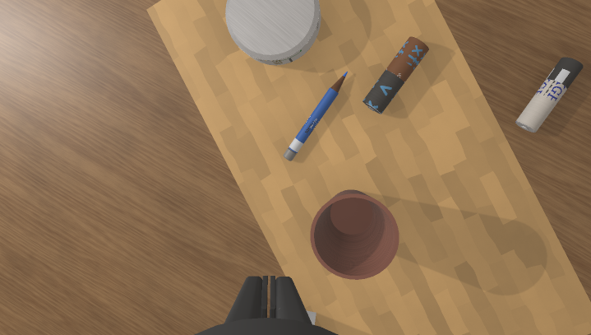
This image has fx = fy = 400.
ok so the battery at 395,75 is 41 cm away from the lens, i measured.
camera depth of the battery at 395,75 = 41 cm.
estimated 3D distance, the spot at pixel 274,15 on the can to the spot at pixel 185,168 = 20.1 cm.
